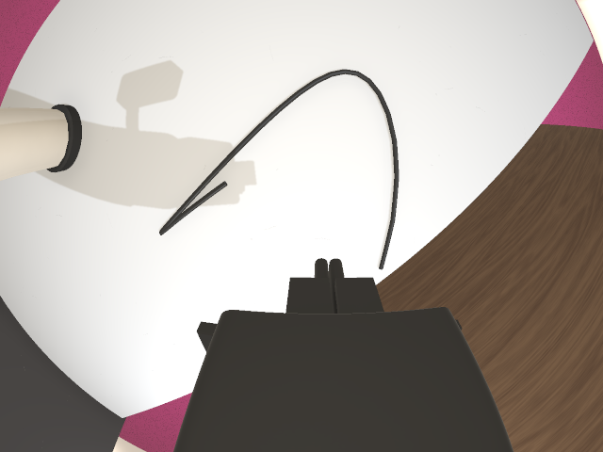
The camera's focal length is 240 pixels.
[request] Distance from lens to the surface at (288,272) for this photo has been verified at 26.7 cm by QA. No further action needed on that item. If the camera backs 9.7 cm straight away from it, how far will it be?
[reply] 36.4 cm
